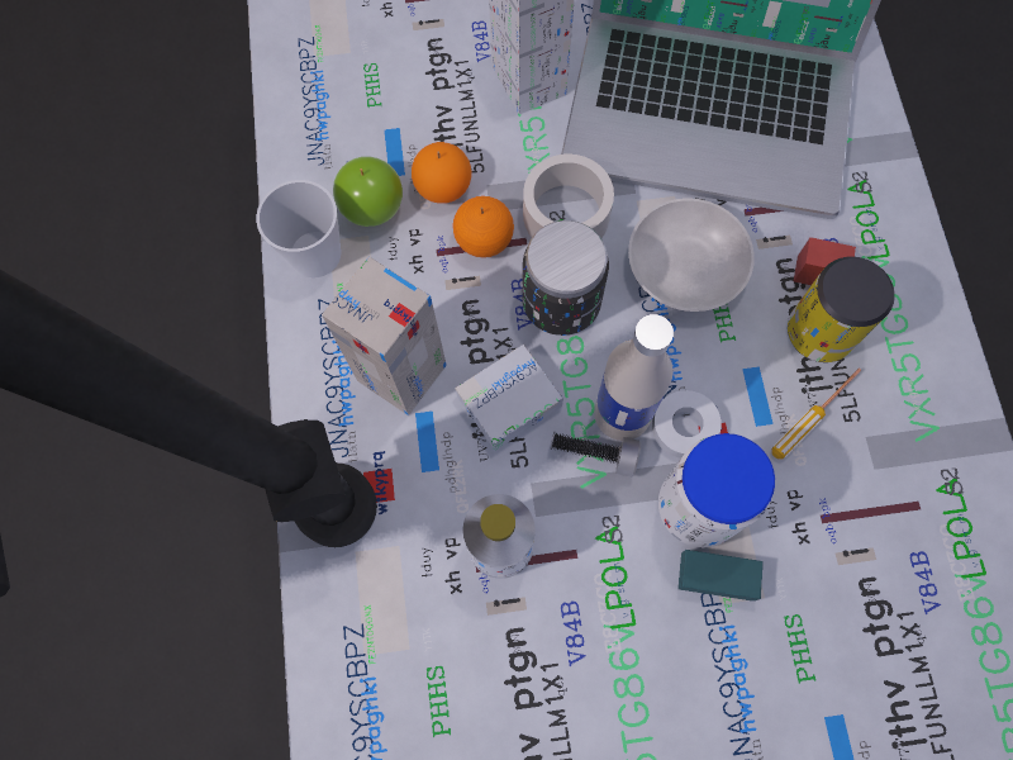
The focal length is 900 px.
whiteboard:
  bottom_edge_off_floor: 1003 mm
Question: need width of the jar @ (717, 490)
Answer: approximately 78 mm

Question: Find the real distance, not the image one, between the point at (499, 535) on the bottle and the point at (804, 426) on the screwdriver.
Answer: approximately 359 mm

